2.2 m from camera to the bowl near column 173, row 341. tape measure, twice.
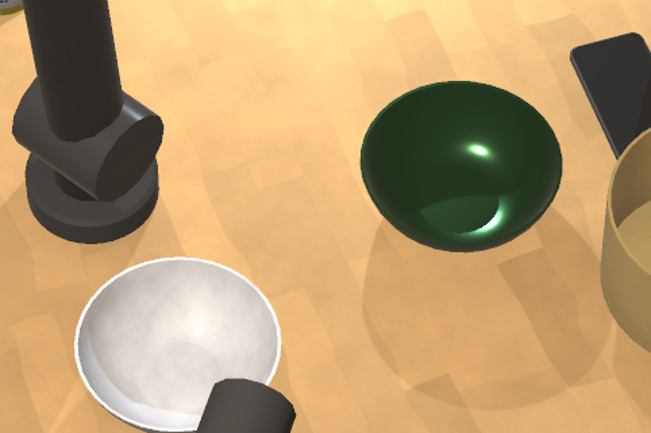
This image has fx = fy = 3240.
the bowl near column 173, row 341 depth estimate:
2.2 m
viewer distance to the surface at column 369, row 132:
2.2 m
